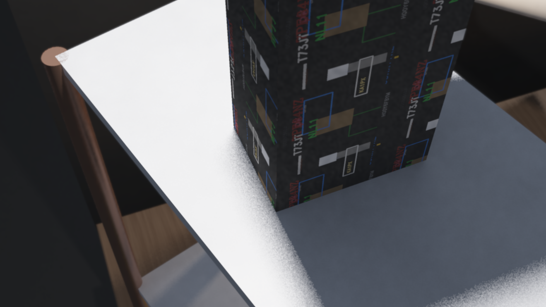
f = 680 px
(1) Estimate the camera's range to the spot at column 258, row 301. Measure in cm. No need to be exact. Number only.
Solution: 31
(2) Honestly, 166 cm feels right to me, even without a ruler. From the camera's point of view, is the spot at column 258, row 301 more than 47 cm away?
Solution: nope
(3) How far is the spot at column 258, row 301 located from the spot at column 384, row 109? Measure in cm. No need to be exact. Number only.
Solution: 11
